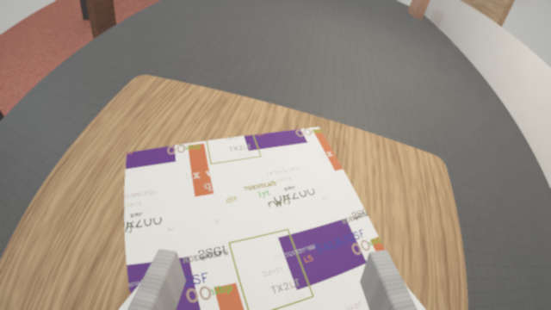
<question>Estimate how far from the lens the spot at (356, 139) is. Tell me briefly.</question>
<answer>The spot at (356, 139) sits about 28cm away.</answer>
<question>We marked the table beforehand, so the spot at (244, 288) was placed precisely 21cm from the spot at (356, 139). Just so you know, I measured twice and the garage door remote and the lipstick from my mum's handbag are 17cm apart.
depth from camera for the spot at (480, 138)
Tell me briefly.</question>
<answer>37cm.</answer>
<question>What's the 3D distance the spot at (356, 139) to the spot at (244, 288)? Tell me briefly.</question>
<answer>Straight line: 21cm.</answer>
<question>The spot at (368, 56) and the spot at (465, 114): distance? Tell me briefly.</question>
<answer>It comes to 25cm.</answer>
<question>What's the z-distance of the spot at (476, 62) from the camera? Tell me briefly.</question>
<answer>Depth: 71cm.</answer>
